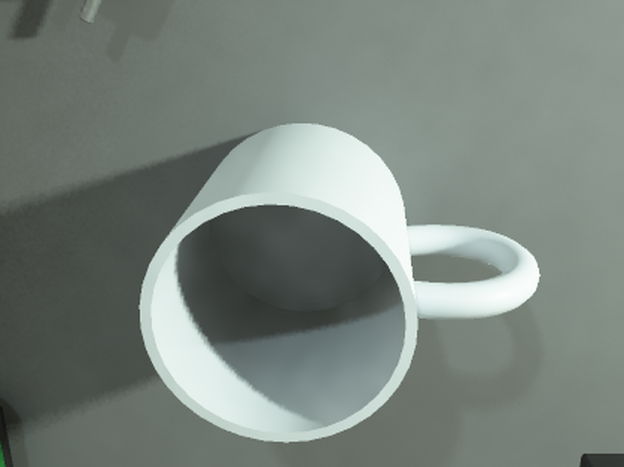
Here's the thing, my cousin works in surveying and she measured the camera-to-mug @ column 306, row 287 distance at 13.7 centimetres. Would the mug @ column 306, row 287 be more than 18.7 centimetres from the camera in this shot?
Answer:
Nope.
